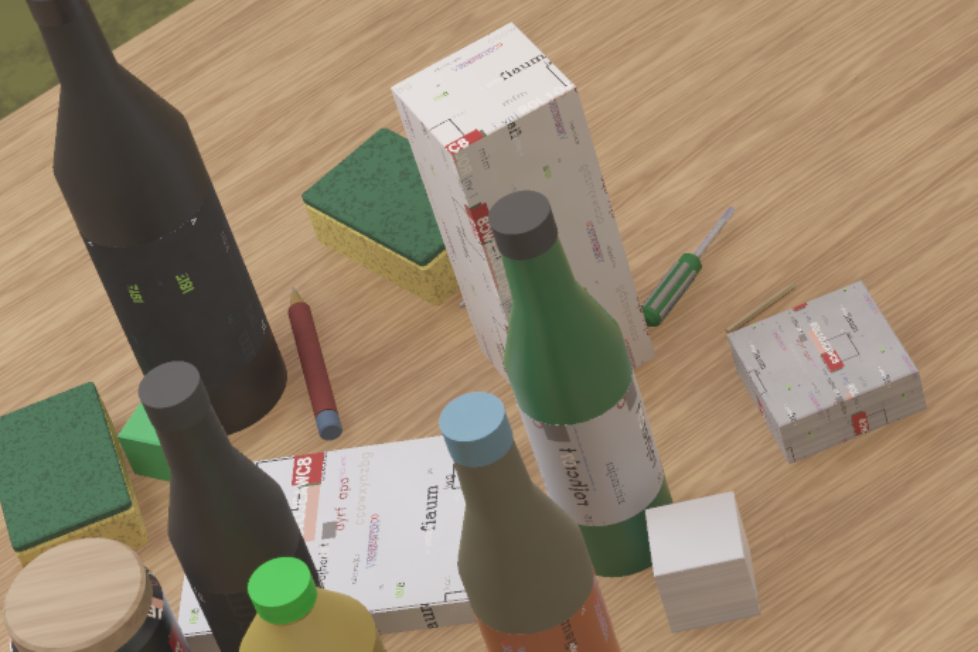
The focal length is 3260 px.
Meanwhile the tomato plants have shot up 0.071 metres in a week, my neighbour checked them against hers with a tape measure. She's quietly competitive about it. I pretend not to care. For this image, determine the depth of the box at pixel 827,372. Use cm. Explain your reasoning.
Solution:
Real span ≈ 8.1 cm
Edges: (753, 401), (899, 342)
Span in pixels = √((899 − 753)² + (401 − 342)²) = 157 px
Distance = focal length × real span / span in pixels = 3260 × 8.1 / 157 = 168.2 cm
